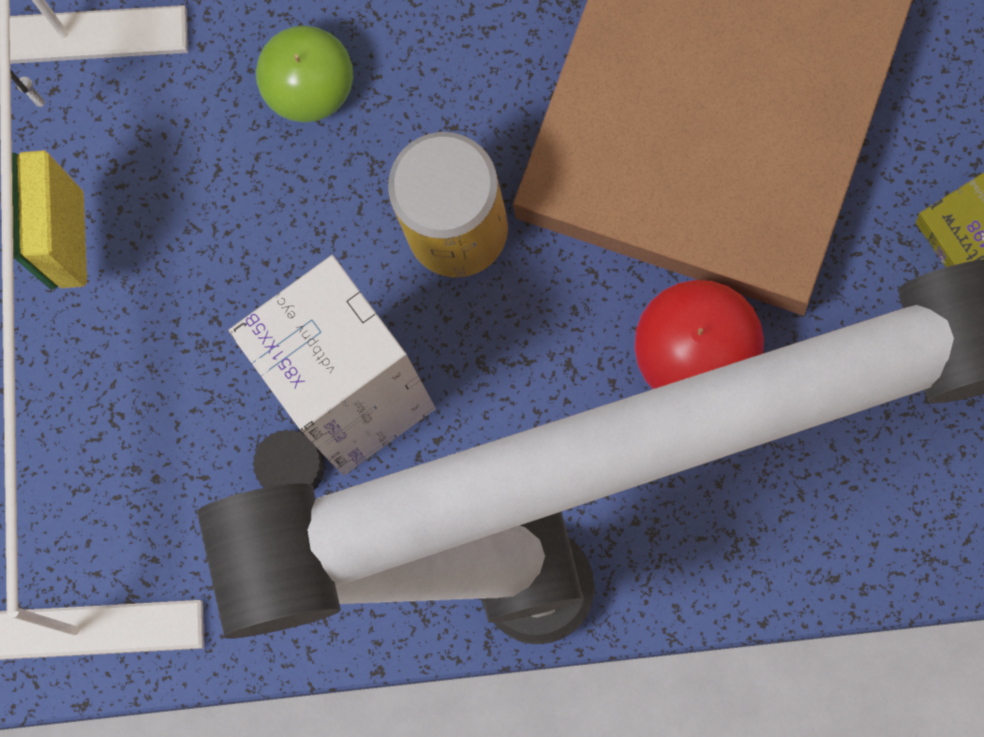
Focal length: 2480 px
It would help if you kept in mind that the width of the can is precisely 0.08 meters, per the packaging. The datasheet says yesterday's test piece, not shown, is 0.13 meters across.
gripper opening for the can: 0.08 meters.
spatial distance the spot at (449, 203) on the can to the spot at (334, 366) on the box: 0.19 meters.
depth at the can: 1.89 meters.
